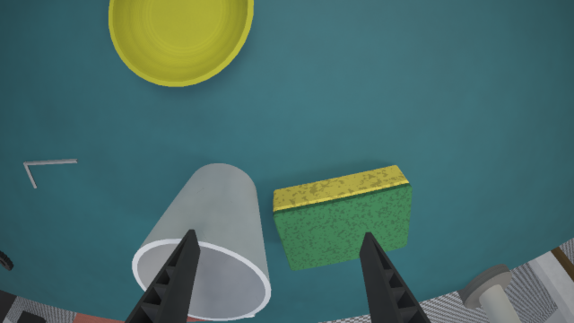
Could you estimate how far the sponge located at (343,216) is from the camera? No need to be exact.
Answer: The sponge located at (343,216) is at a depth of 0.18 metres.
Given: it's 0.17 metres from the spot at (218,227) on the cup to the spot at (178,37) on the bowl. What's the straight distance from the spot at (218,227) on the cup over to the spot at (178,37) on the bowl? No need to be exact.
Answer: A straight line from the spot at (218,227) on the cup to the spot at (178,37) on the bowl would be 0.17 metres long.
